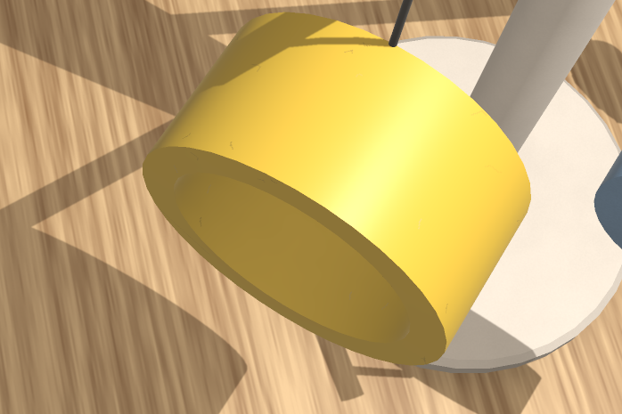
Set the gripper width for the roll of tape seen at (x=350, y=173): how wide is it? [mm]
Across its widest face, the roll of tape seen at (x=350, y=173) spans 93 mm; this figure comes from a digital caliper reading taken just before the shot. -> 93
